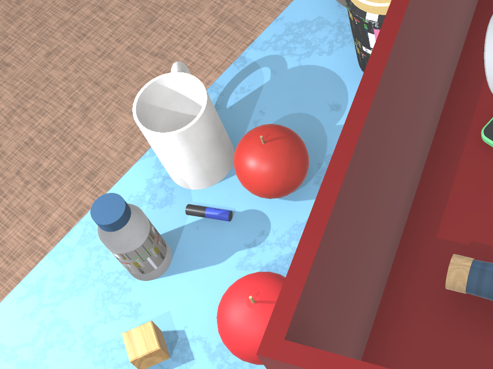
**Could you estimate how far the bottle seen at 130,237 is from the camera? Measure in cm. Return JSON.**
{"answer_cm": 71.9}

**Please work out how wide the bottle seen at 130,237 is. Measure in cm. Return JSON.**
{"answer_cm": 4.1}

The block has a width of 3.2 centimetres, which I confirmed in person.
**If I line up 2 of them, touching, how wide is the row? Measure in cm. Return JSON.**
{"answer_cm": 6.4}

